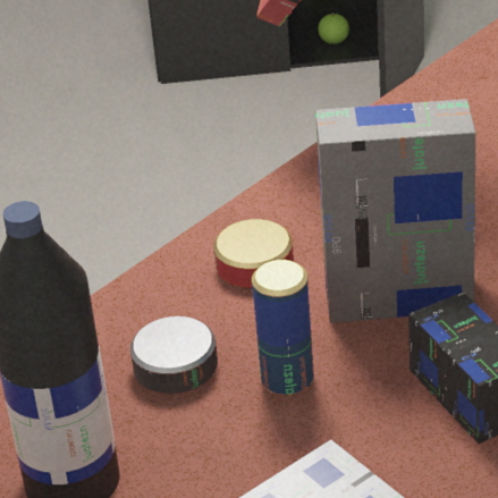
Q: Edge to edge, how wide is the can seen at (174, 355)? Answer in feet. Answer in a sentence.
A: I'd say 0.3 feet.
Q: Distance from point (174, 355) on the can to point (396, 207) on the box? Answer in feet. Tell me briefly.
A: 0.9 feet or so.
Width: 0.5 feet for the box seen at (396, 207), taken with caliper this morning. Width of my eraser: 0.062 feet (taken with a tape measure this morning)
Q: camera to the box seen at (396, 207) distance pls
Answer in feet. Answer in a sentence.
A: The camera is 5.3 feet from the box seen at (396, 207).
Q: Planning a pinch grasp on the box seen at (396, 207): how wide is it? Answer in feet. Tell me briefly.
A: 0.5 feet
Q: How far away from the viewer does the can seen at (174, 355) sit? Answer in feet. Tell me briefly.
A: Depth: 5.3 feet.
